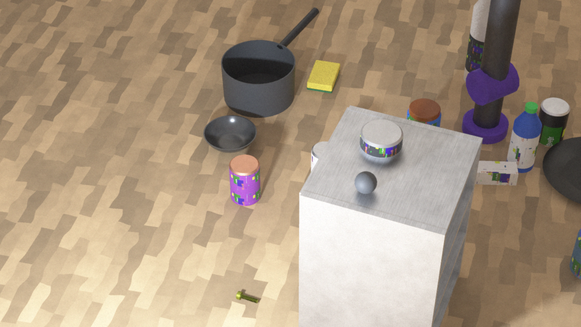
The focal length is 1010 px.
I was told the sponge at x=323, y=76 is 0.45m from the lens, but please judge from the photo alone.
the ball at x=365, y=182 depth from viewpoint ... 1.89m
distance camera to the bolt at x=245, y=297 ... 2.24m
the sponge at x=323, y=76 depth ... 2.81m
